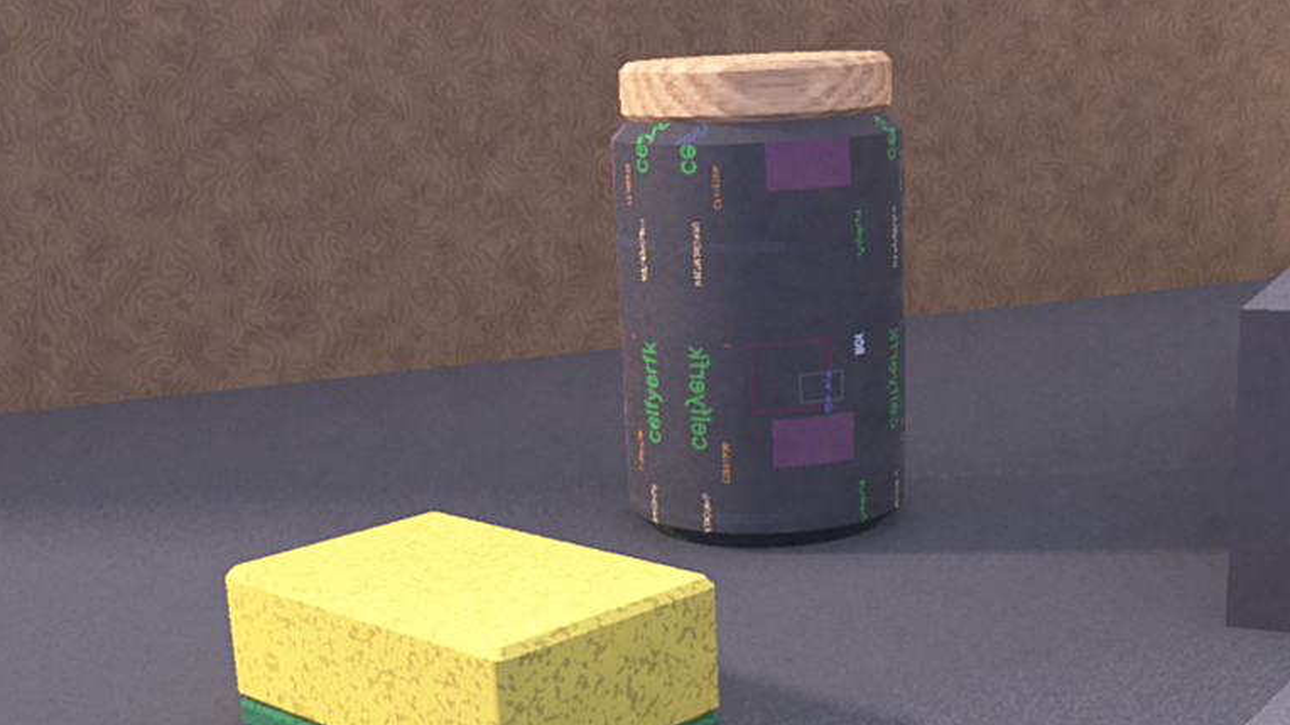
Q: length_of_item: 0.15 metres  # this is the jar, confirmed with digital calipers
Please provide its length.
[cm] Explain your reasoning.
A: Real size = 15.0 cm (given)
Answer: 15.0 cm
